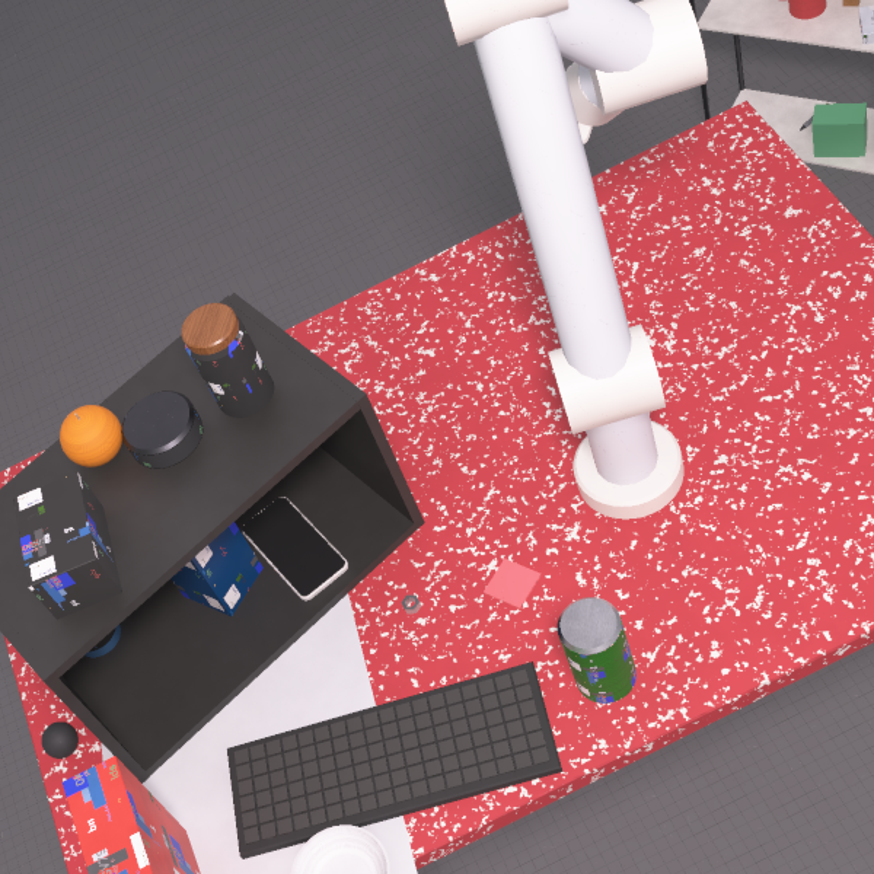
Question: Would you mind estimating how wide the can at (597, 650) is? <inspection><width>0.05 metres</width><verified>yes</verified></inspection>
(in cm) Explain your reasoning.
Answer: Physical size = 5.0 cm (your figure)
Answer: 5.0 cm
